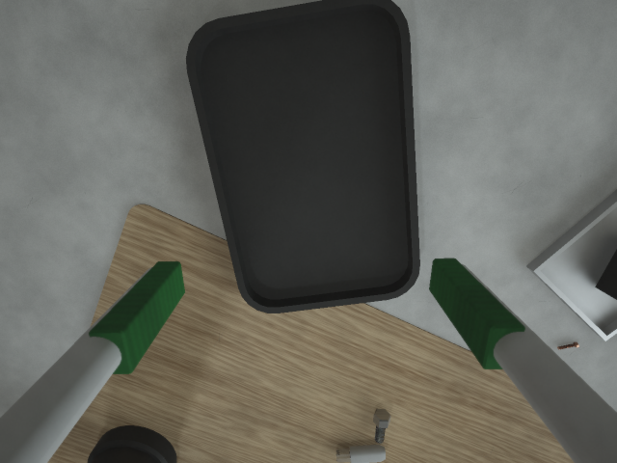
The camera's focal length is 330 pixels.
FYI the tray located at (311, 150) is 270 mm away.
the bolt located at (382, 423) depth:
344 mm.
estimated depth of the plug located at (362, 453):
364 mm.
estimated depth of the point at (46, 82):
260 mm.
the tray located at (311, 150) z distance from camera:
270 mm.
